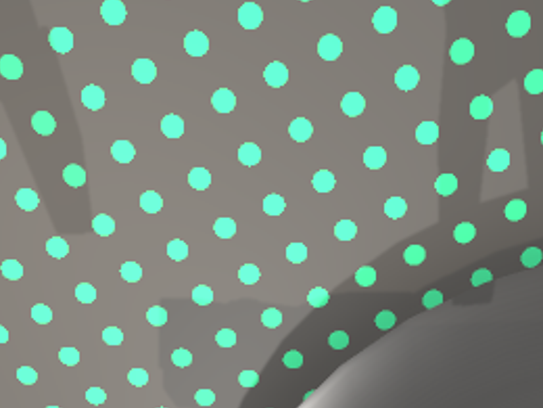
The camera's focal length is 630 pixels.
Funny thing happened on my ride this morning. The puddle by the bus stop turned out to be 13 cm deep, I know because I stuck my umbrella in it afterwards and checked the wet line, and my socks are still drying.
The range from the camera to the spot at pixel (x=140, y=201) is 16.8 cm.
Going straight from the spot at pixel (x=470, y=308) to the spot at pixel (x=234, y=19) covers 9.1 cm.
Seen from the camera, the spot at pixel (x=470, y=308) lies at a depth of 15.6 cm.
